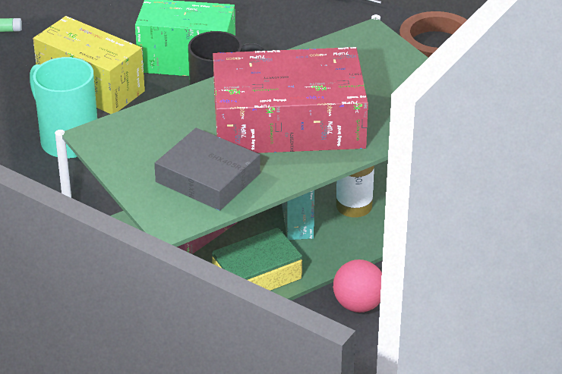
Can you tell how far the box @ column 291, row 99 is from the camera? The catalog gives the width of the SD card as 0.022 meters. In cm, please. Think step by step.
True size ≈ 16.1 cm
Edge pixels: (215, 103), (366, 97)
Apparent size = √((366 - 215)² + (103 - 97)²) = 151 px
Focal length ≈ 1500 px
Depth = focal length × true size / apparent size = 1500 × 16.1 / 151 = 159.9 cm
